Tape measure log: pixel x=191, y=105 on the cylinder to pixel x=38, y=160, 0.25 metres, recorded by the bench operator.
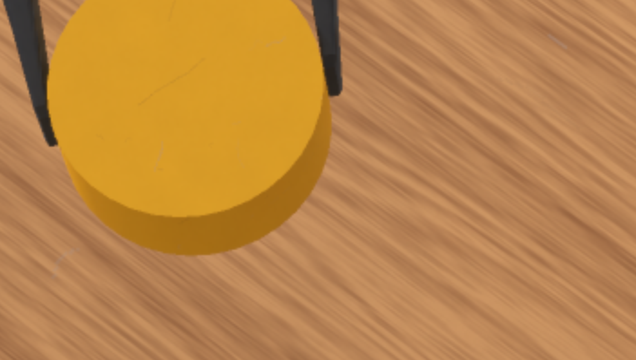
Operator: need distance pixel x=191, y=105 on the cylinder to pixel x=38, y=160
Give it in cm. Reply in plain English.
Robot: I get 25 cm.
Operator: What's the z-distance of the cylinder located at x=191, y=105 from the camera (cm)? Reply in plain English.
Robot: Depth: 78.3 cm.
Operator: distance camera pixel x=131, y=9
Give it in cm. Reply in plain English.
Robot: The camera is 78.9 cm from pixel x=131, y=9.
